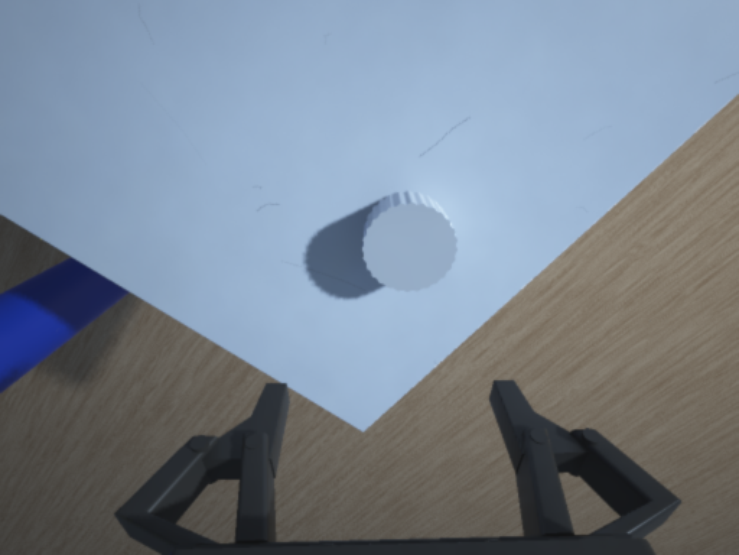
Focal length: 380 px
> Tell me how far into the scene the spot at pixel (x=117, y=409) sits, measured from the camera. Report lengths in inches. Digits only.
52
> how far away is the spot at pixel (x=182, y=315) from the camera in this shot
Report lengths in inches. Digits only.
11.4
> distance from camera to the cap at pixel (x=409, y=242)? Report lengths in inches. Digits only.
9
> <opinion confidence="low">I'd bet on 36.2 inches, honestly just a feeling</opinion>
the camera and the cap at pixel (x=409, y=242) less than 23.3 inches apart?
Yep
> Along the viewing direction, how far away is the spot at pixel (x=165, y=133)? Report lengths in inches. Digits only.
9.2
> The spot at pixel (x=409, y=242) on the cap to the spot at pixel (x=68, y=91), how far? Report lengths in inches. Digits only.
8.7
